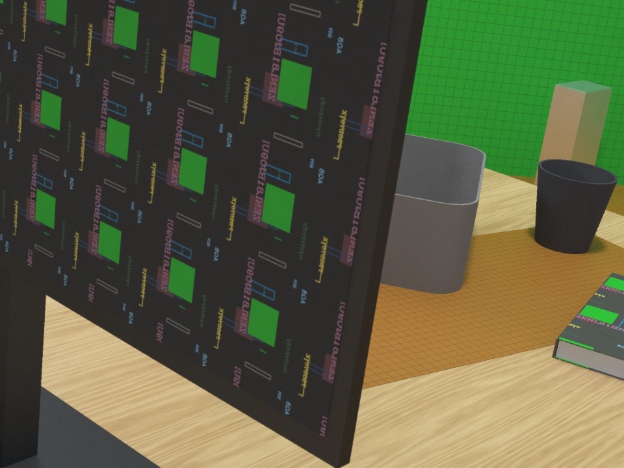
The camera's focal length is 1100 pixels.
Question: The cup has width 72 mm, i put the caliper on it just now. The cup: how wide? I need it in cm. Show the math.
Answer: True size ~ 7.2 cm (given)
No estimate is needed, so the answer is 7.2 cm.
